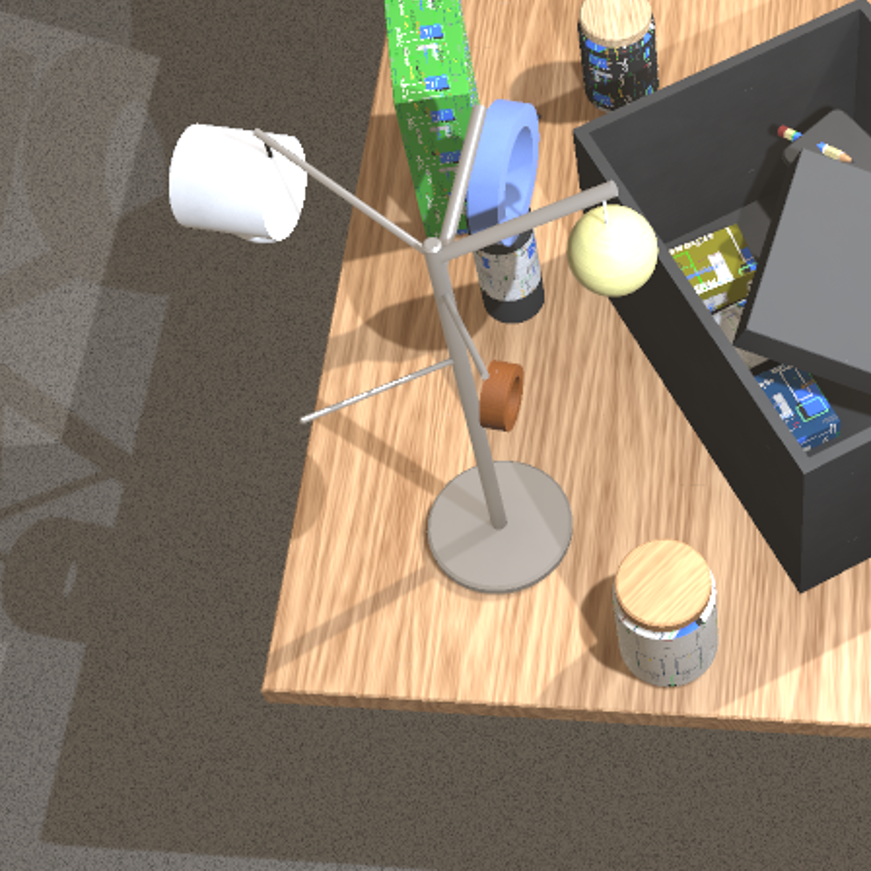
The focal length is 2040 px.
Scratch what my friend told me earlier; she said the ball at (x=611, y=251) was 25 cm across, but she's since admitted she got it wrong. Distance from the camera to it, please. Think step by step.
Physical span ~ 6.4 cm
Endpoints: (566, 251), (656, 251)
Span in the image = 656 - 566 = 90 px
Distance from the camera = focal length * physical span / span in the image = 2040 * 6.4 / 90 = 145.1 cm
